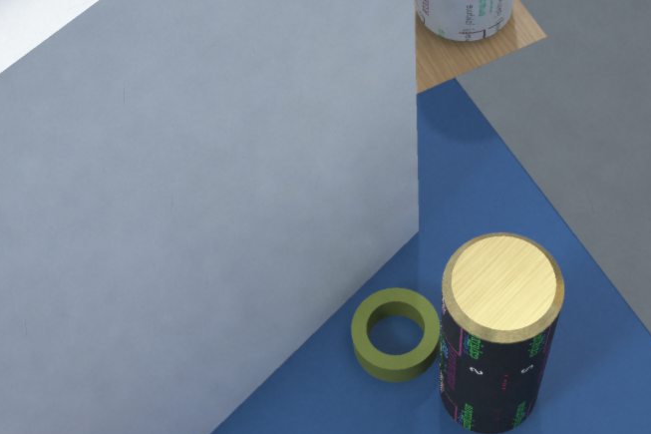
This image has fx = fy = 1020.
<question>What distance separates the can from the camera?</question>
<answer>42.7 cm.</answer>
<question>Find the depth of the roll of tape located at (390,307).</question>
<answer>56.8 cm.</answer>
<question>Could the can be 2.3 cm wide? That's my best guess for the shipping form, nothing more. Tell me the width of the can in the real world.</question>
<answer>5 cm.</answer>
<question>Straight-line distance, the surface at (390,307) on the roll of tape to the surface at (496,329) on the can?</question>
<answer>14.8 cm.</answer>
